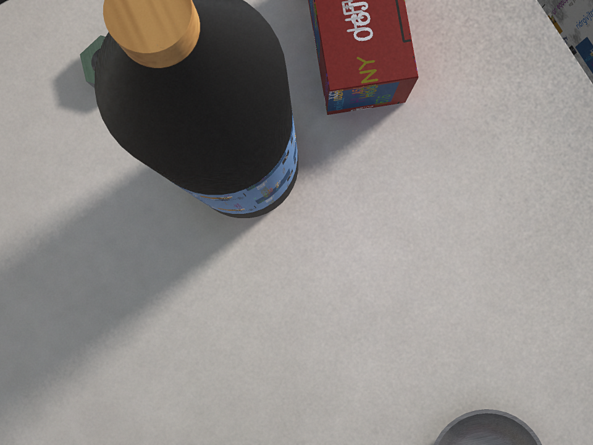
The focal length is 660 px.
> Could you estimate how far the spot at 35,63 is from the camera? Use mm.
545
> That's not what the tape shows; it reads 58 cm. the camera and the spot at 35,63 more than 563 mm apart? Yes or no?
Yes.
